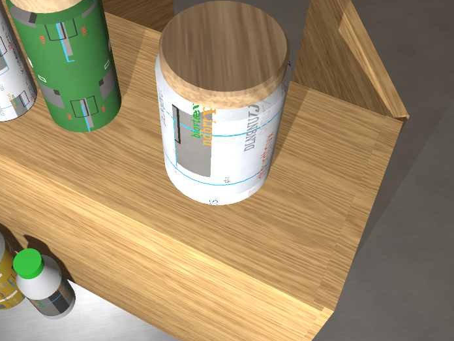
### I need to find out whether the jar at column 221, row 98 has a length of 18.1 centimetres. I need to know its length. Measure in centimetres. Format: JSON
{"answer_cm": 14.3}

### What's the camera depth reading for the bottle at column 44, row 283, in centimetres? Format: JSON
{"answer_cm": 57.4}

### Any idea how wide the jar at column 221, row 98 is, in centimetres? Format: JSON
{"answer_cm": 7.6}

